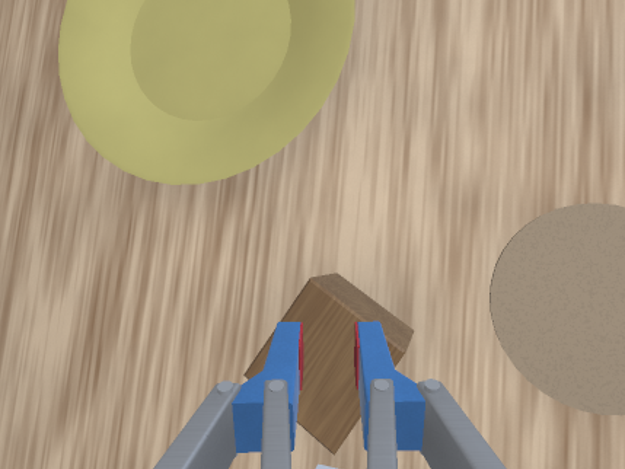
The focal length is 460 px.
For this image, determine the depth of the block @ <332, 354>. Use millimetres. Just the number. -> 198
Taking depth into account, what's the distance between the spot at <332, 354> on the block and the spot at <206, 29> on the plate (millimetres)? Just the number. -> 209
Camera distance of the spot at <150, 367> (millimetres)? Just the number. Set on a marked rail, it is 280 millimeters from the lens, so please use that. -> 280
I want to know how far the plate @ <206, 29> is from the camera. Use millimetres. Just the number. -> 276
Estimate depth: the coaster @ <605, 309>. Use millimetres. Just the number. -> 211
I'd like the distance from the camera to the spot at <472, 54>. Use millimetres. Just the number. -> 235
